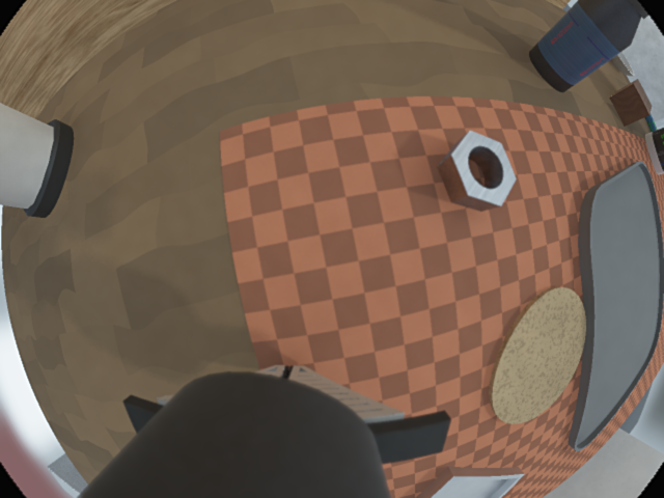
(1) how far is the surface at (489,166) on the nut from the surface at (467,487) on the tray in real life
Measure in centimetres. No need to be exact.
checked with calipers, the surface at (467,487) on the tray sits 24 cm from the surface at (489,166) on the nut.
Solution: Taking depth into account, the surface at (467,487) on the tray and the surface at (489,166) on the nut are 24 cm apart.
